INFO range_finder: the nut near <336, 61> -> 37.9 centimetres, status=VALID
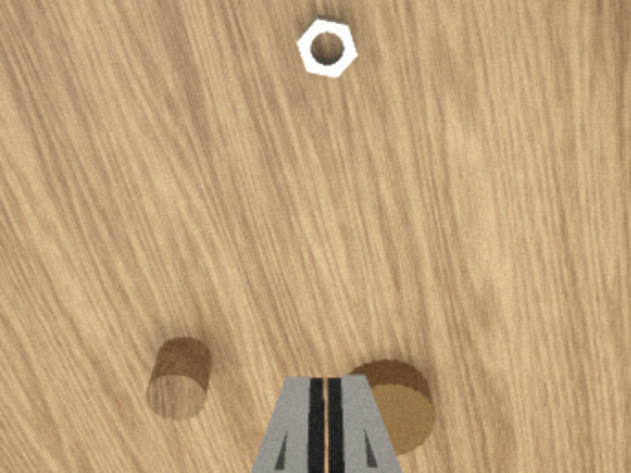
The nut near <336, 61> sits 37.9 centimetres from the camera.
